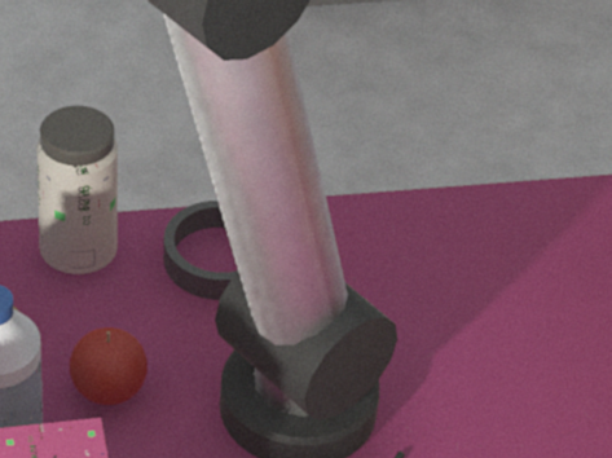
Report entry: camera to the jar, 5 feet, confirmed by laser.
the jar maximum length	0.4 feet.
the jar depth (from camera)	5 feet.
